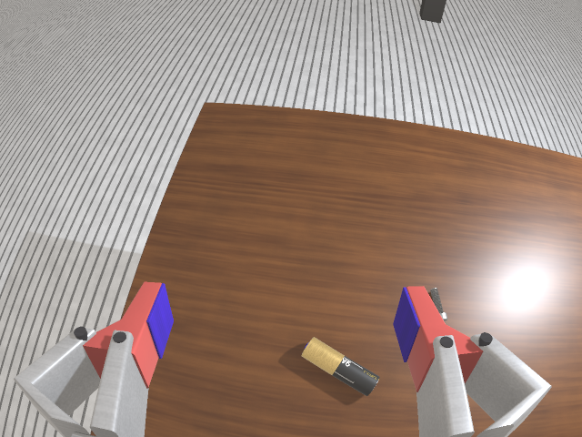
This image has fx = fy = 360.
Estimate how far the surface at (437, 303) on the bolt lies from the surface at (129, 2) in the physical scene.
266.5 cm
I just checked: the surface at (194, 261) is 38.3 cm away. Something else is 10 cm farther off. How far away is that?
48.3 cm
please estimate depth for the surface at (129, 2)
213.1 cm
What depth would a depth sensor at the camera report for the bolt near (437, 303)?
34.3 cm
